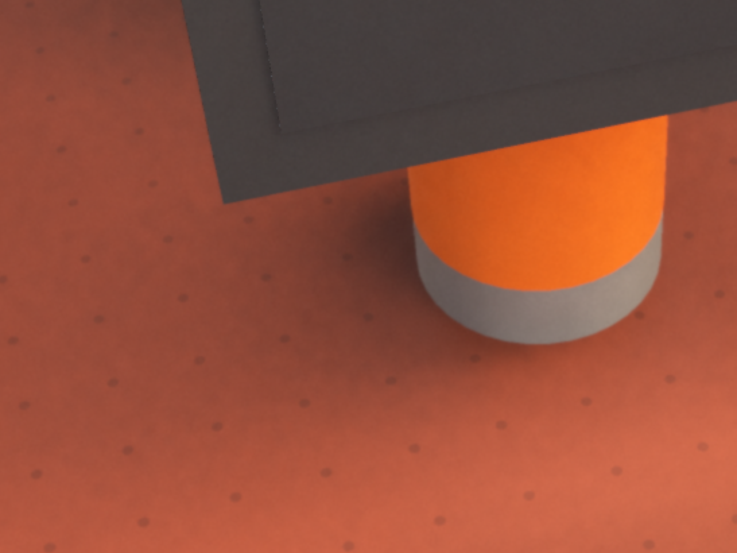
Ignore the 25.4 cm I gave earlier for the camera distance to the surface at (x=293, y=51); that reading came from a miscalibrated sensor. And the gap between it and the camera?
23.2 cm
